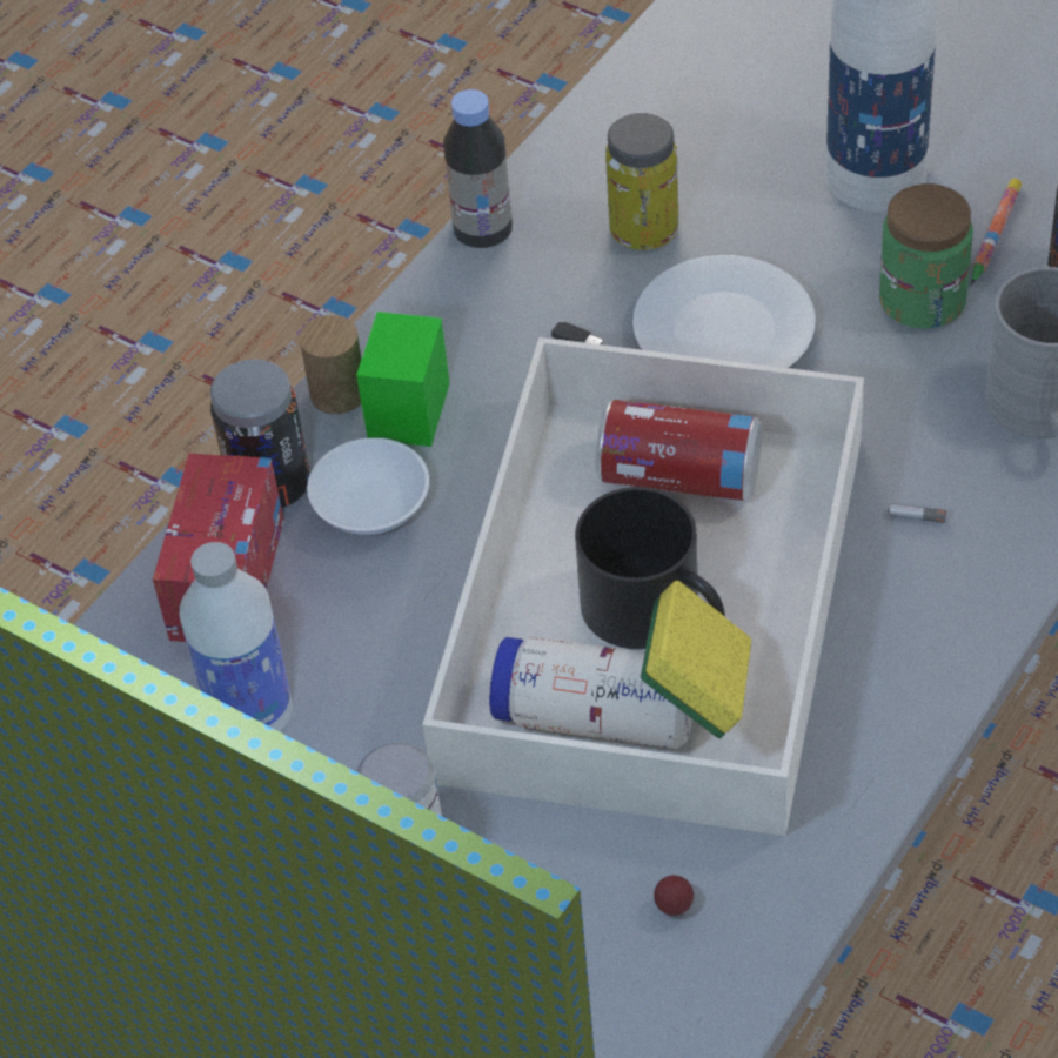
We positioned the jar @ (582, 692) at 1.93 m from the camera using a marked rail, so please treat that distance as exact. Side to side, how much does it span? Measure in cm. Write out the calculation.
Distance = 193.0 cm (given)
Edge pixels: (586, 736), (599, 645)
Size in the image = √((599 − 586)² + (736 − 645)²) = 92 px
Focal length ≈ 2670 px
True size = distance × size in the image ÷ focal length = 193.0 × 92 ÷ 2670 = 6.7 cm
